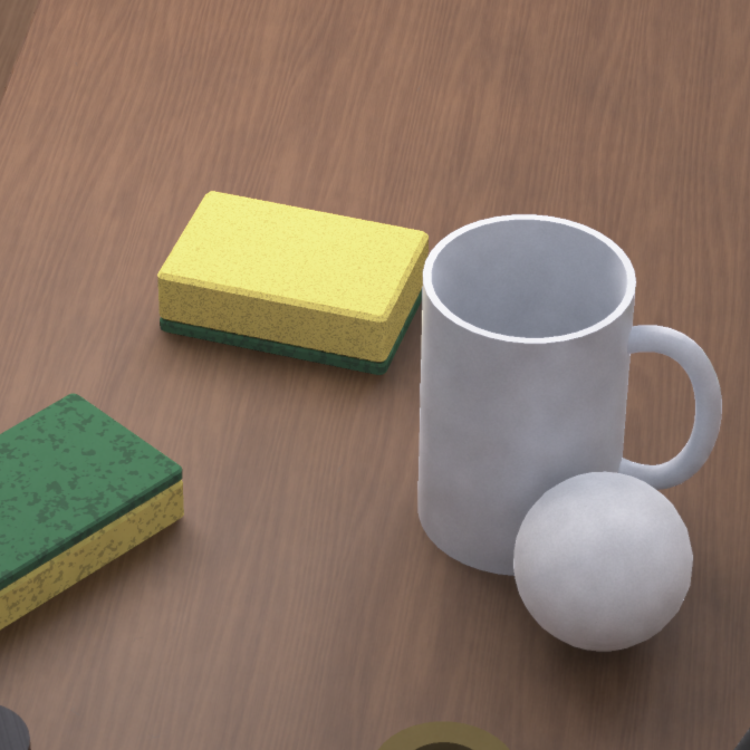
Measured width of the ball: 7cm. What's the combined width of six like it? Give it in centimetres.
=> Going by the figure you gave, it's 42cm.
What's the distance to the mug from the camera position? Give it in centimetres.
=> Depth: 126cm.
